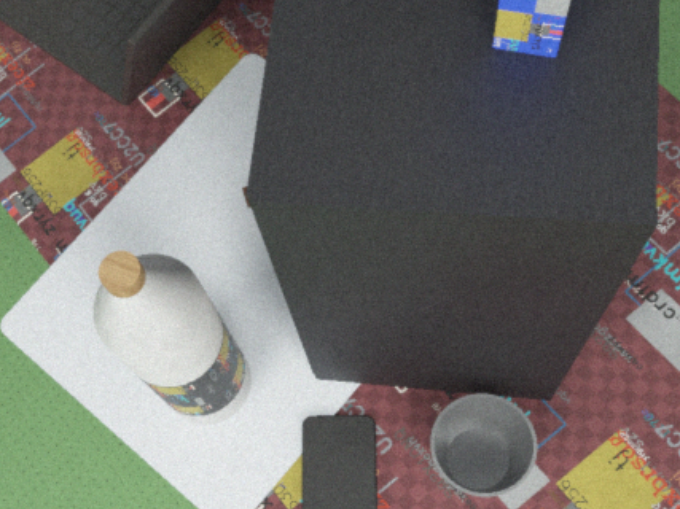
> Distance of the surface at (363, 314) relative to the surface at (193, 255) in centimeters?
32 centimetres
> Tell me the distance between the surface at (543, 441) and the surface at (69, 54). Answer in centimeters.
66 centimetres
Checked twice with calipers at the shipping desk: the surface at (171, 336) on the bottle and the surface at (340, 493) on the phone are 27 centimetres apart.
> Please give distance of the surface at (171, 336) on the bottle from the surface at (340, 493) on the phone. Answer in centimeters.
27 centimetres
